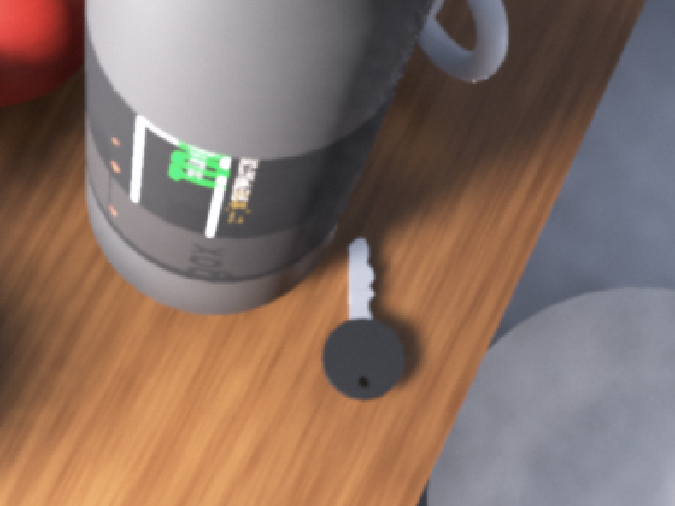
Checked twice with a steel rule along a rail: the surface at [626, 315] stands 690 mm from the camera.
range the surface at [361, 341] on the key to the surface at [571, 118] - 114 mm
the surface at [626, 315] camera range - 690 mm
